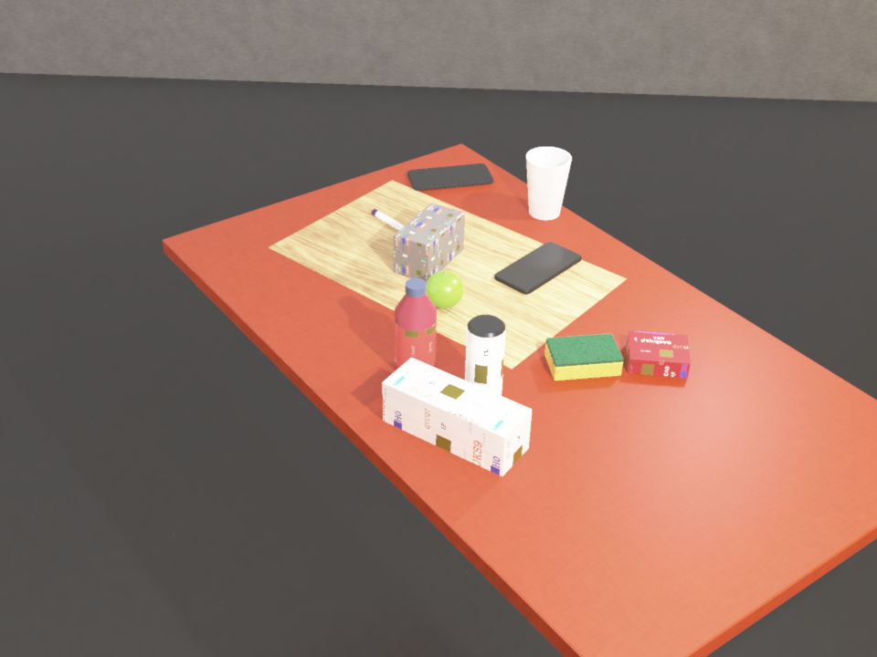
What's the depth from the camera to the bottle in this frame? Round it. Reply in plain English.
1.6 meters.
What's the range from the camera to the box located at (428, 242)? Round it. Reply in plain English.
It's 1.8 meters away.
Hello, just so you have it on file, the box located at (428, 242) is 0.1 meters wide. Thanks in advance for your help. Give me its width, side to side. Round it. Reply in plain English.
According to the information above, 0.1 meters.
